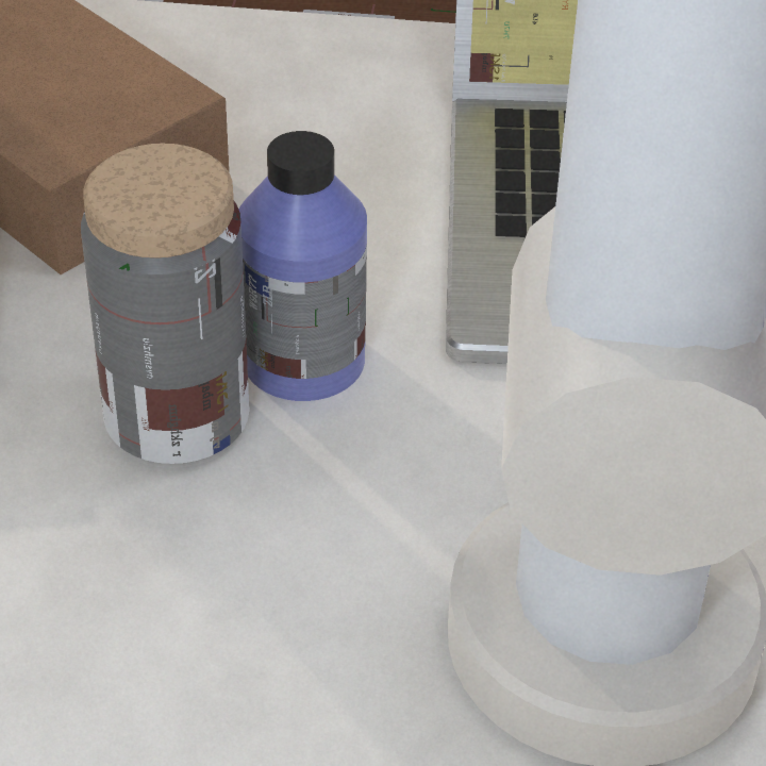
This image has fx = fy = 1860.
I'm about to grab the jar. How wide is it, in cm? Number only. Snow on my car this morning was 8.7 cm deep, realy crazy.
6.7

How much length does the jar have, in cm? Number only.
14.8

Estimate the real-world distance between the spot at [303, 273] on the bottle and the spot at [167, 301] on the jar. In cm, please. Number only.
7.8

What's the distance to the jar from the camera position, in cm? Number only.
78.6

